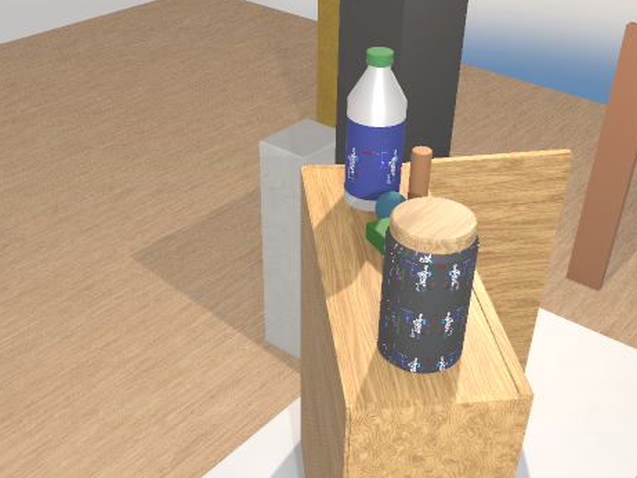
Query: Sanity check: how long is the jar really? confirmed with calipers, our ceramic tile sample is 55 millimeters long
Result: approximately 159 millimeters
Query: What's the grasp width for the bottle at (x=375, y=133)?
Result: approximately 66 millimeters
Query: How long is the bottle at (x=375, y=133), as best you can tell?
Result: approximately 192 millimeters
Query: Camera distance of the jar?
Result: approximately 698 millimeters
